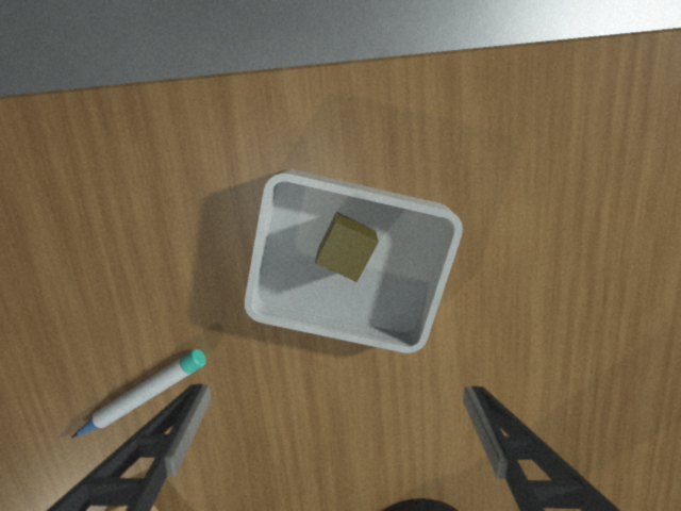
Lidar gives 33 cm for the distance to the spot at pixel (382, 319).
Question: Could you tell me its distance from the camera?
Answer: 33 cm

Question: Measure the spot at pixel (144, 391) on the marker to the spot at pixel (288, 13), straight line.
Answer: 84 cm

